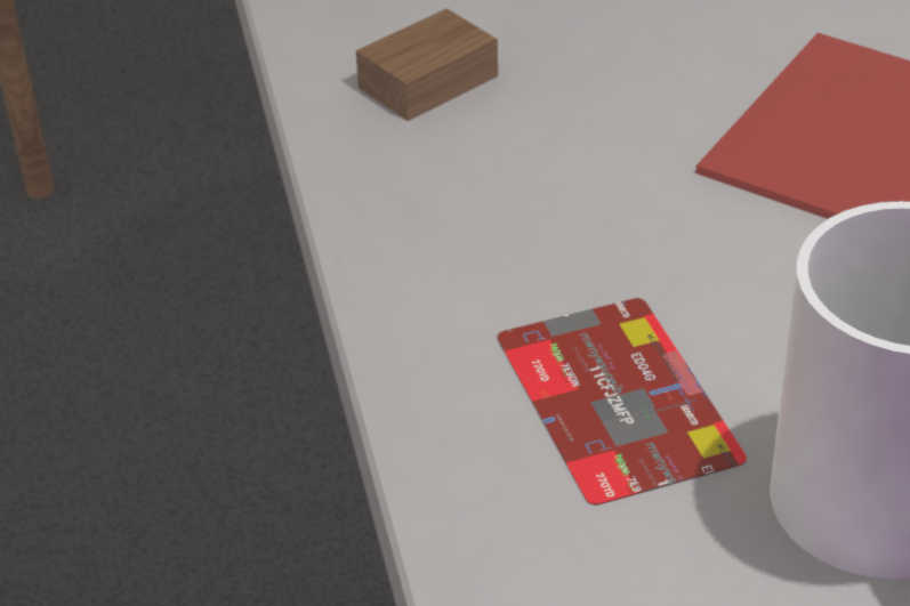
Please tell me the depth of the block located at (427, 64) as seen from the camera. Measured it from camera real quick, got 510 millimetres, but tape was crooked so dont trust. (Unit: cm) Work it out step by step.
Physical span ≈ 5.4 cm
Edge pixels: (366, 93), (490, 35)
Apparent span = sqrt((490 - 366)^2 + (93 - 35)^2) = 137 px
Focal length ≈ 1870 px
Distance from the camera = focal length * physical span / apparent span = 1870 * 5.4 / 137 = 73.7 cm
